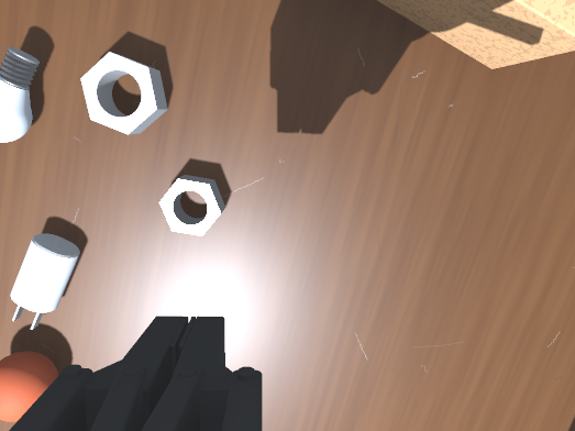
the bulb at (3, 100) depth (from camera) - 0.235 m
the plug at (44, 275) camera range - 0.262 m
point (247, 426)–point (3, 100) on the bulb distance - 0.23 m
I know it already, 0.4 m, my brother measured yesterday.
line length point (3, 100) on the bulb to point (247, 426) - 0.4 m
